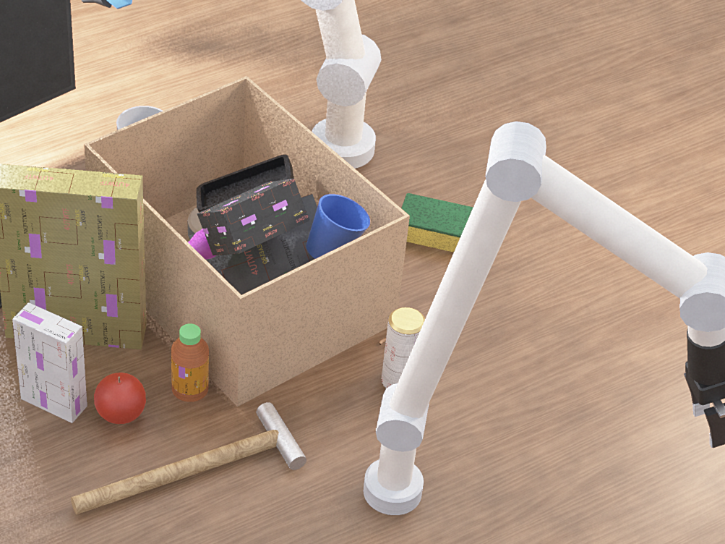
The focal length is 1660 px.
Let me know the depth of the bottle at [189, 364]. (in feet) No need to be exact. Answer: 8
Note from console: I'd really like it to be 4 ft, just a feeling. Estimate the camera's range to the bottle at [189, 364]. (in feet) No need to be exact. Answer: 8
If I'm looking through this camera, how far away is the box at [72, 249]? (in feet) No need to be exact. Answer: 8
